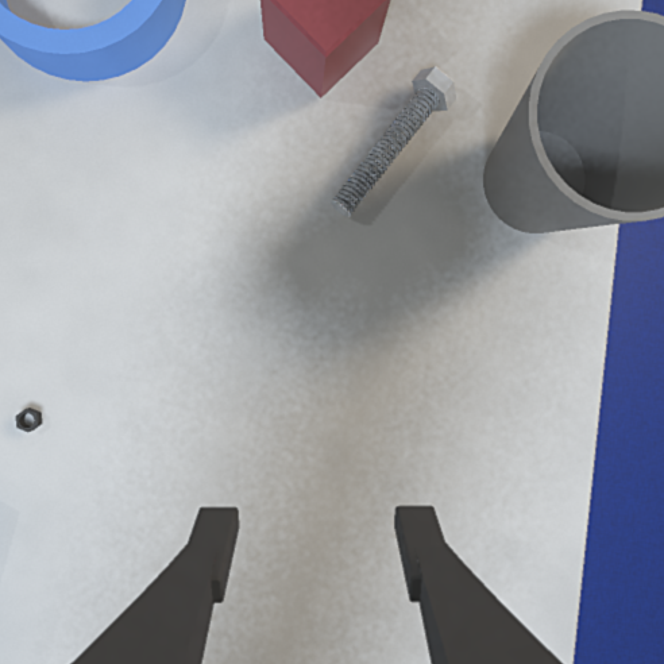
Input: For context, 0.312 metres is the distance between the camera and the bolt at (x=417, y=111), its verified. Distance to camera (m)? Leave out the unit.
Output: 0.312
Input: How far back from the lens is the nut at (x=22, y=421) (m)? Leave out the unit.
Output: 0.305
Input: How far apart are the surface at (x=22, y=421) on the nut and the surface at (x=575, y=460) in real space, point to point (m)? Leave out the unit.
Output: 0.335
